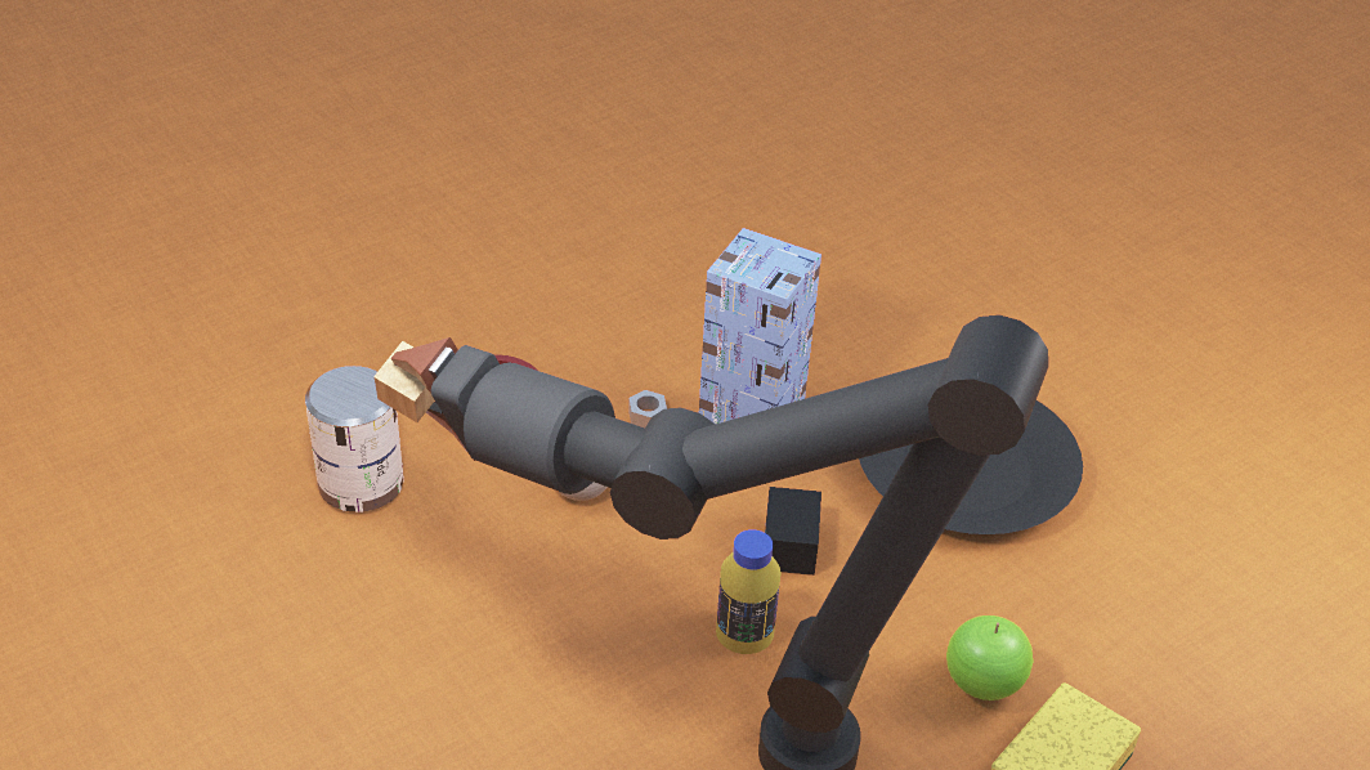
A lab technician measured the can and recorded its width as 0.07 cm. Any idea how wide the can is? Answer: It looks closer to 0.07 m, so I'd double-check that 0.07 cm.
